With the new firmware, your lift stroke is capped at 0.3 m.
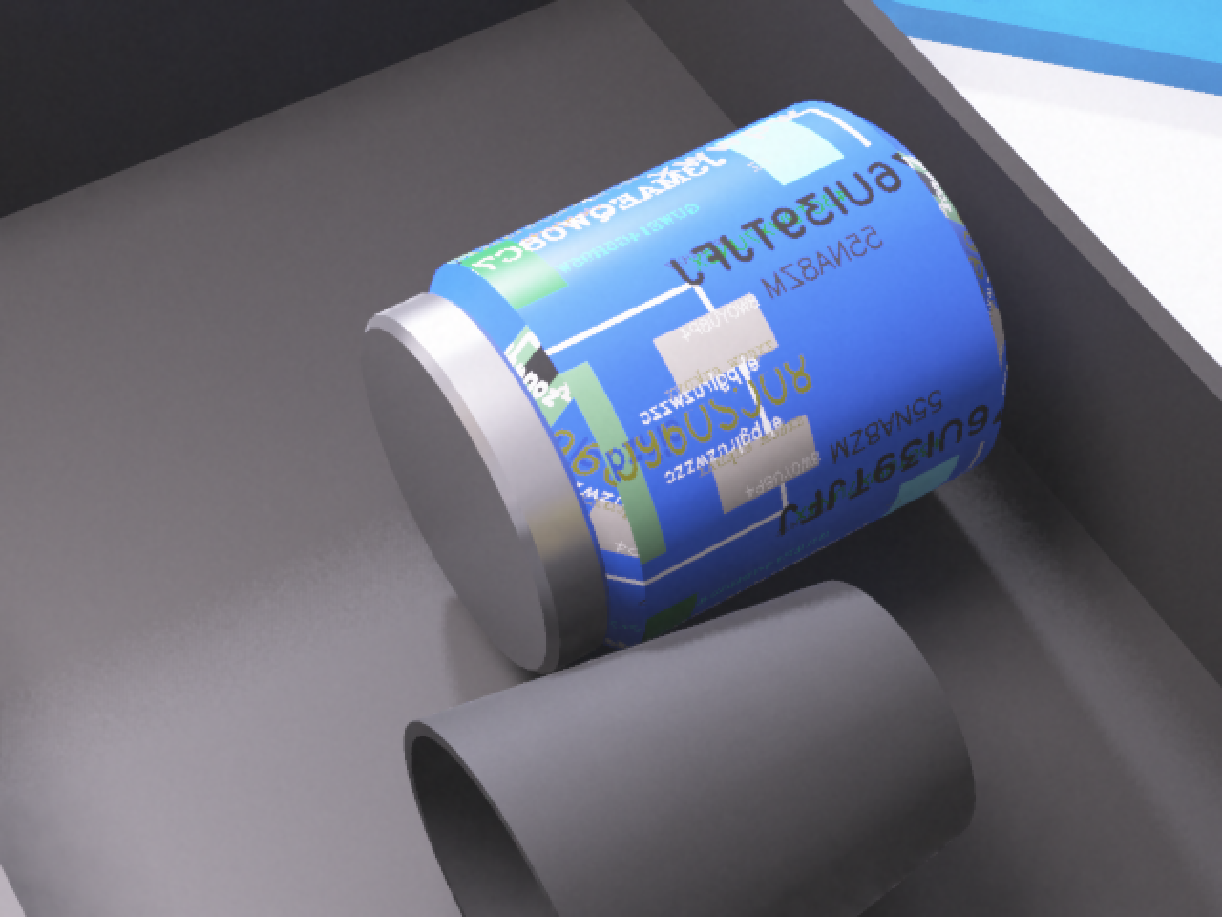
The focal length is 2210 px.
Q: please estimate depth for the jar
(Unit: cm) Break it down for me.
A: Real span ≈ 8.6 cm
Endpoints: (607, 191), (780, 570)
Span in the image = √((780 - 607)² + (570 - 191)²) = 417 px
Distance from the camera = focal length · real span / span in the image = 2210 · 8.6 / 417 = 45.6 cm
